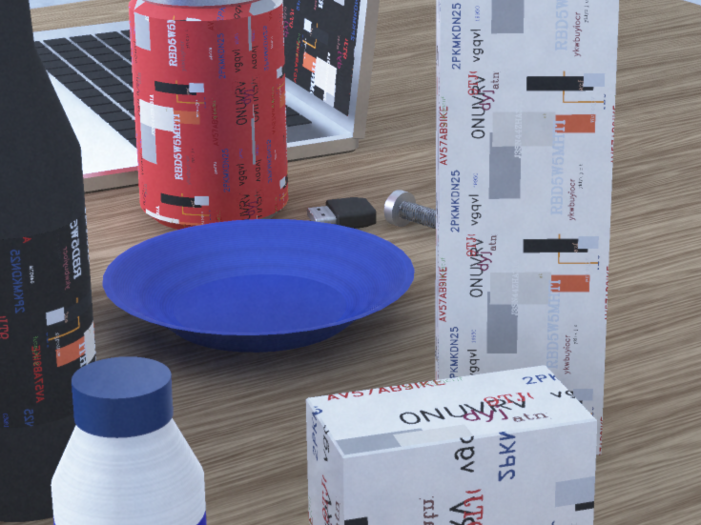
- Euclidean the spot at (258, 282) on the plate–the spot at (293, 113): 253 mm
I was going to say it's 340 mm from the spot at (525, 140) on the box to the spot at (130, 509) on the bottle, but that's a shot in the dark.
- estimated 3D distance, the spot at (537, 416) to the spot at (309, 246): 291 mm
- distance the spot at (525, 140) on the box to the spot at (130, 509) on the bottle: 234 mm
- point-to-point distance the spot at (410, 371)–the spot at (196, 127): 211 mm
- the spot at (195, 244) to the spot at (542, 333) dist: 256 mm
